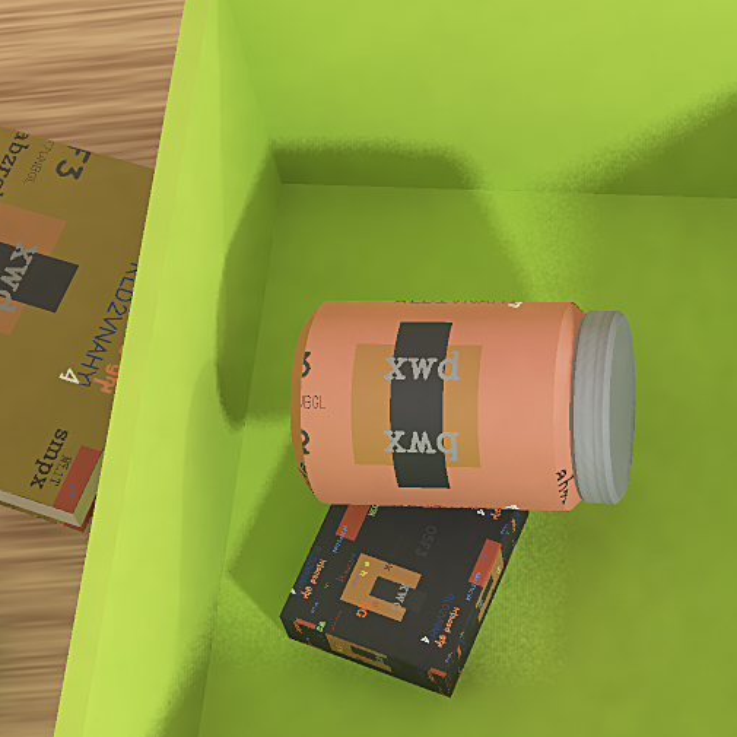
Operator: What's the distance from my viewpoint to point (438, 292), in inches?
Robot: The depth at point (438, 292) is 40.4 in.
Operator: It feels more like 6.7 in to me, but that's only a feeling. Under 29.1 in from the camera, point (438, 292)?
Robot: No.
